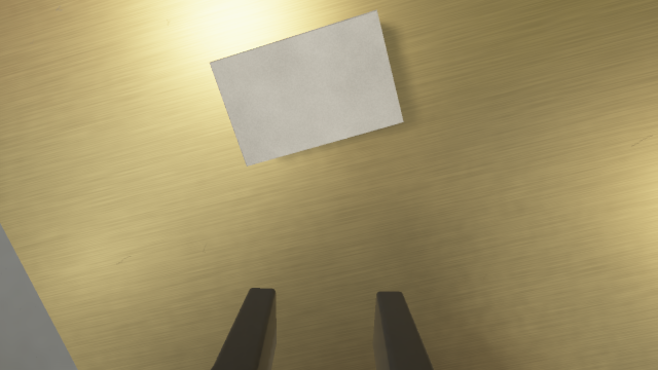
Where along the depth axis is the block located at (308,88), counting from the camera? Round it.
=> Roughly 8 inches
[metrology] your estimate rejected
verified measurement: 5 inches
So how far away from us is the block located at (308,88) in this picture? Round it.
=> 5 inches
